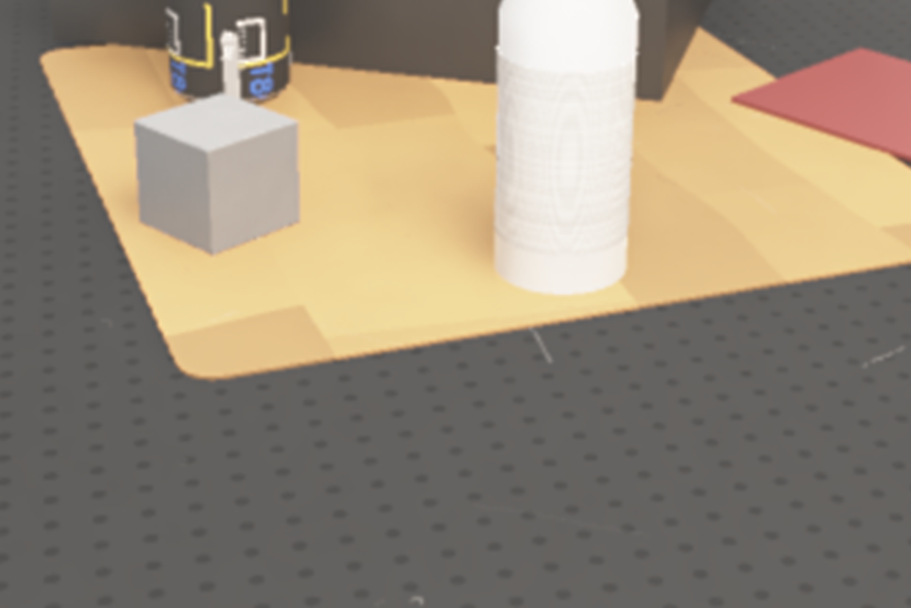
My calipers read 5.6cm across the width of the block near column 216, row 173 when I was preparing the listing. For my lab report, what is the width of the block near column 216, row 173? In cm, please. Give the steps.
Physical size: about 5.6 cm, as given
So the width is 5.6 cm.
